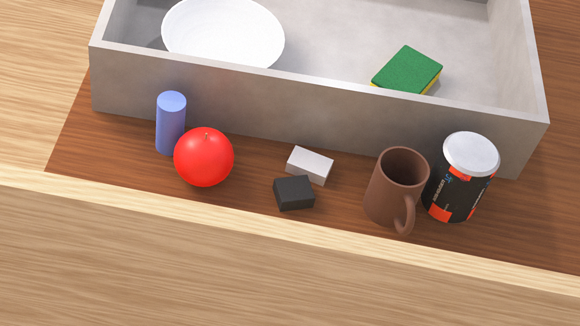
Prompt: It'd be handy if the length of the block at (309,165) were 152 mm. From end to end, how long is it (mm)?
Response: 57 mm

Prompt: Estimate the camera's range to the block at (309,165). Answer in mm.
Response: 1053 mm

